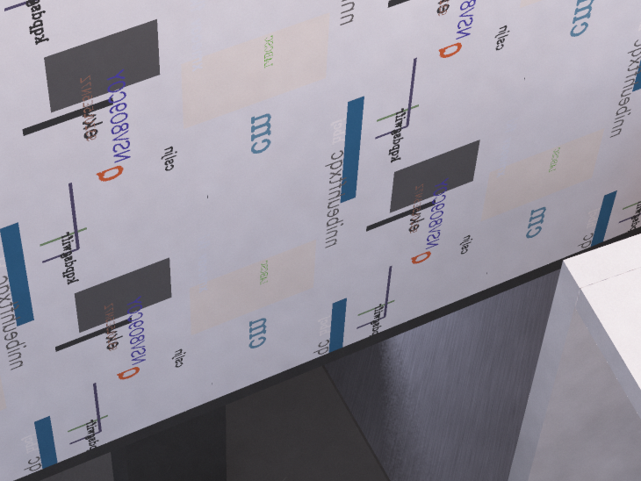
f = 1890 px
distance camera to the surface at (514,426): 106.4 cm
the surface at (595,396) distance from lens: 89.4 cm
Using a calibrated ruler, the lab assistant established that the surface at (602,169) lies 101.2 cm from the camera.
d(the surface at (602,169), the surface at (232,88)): 28.2 cm
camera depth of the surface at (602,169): 101.2 cm
